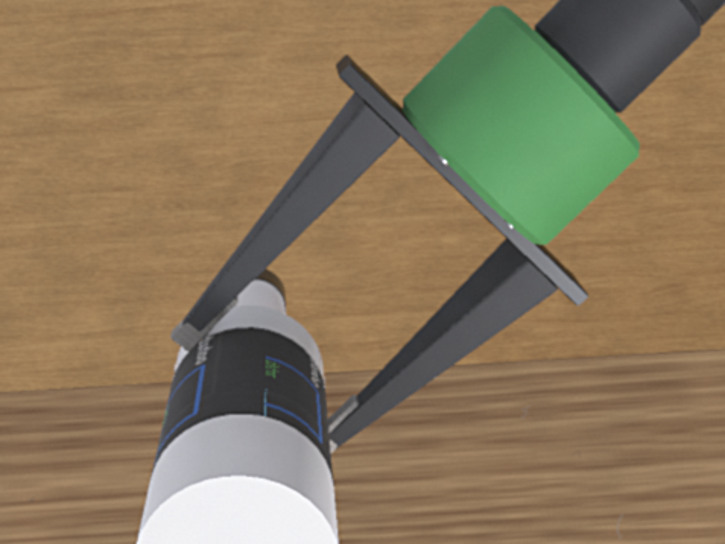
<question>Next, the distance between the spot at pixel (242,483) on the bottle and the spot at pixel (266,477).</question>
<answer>about 0.3 inches</answer>
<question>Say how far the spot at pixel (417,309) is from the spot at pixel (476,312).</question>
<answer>about 35.8 inches</answer>
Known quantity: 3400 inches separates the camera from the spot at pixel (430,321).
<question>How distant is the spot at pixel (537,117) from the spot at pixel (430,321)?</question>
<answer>about 4 inches</answer>
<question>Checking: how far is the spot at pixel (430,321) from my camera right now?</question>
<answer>I think there's been a mix-up: it looks like 17.3 inches, not 3400 inches.</answer>
